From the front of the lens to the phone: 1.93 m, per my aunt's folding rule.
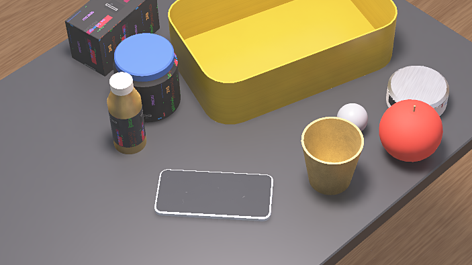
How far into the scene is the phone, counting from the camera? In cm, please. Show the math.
Distance from the camera = 193.0 cm (as stated)
Answer: 193.0 cm
